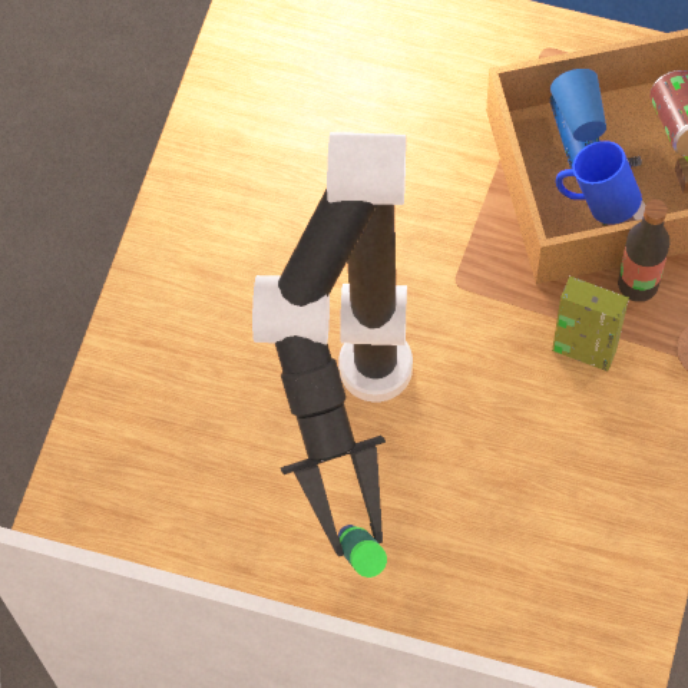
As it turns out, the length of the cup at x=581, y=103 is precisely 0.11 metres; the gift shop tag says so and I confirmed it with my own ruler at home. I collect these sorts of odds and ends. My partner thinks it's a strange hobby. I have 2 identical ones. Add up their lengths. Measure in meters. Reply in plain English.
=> Going by the figure you gave, it's 0.22 metres.
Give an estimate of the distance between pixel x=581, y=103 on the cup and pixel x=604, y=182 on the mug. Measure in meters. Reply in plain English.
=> It comes to 0.14 metres.
